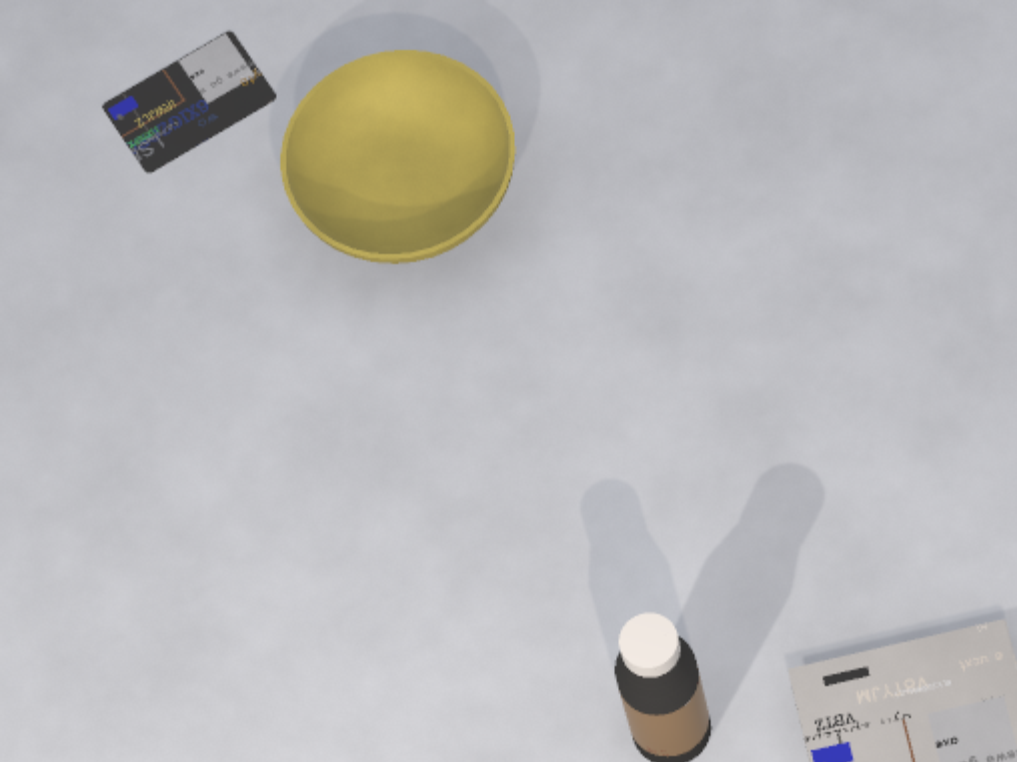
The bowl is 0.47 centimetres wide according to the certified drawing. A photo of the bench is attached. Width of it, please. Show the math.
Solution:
0.47 centimetres can't be right, so I'll go by the picture.
Depth ≈ 259.1 cm
Endpoints: (281, 157), (513, 157)
Size in the image = 513 − 281 = 232 px
Focal length ≈ 4670 px
True size = depth × size in the image / focal length = 259.1 × 232 / 4670 = 12.9 cm
